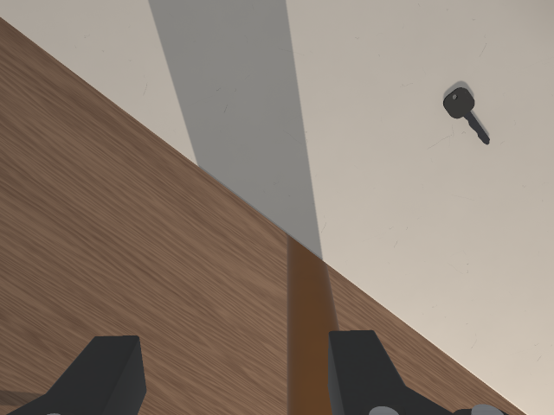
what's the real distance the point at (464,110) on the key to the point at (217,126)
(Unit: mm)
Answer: 195 millimetres.
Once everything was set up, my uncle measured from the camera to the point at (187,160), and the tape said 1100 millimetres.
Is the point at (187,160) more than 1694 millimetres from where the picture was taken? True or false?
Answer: False.
